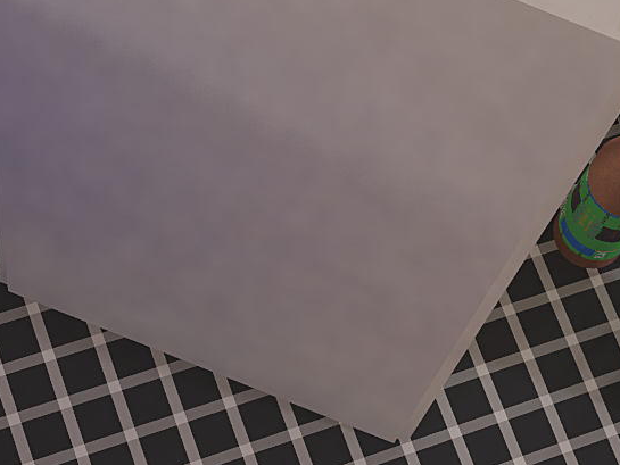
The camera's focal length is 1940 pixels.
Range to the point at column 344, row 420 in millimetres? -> 1128 mm.
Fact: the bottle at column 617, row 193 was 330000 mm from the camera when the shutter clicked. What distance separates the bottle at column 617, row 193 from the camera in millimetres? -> 330000 mm can't be right. It looks like about 1086 mm.
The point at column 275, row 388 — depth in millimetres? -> 1121 mm.
